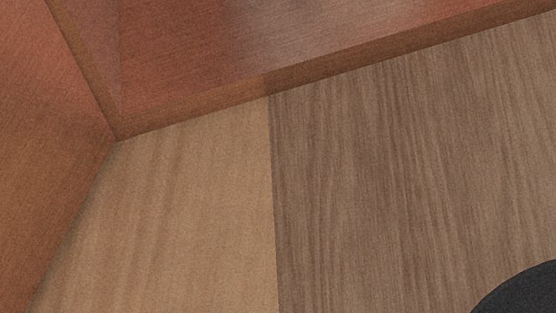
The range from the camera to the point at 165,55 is 34.9 inches.
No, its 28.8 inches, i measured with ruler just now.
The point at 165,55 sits 28.8 inches from the camera.
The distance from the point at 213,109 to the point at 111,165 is 2 inches.
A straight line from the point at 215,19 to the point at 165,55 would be 1.2 inches long.
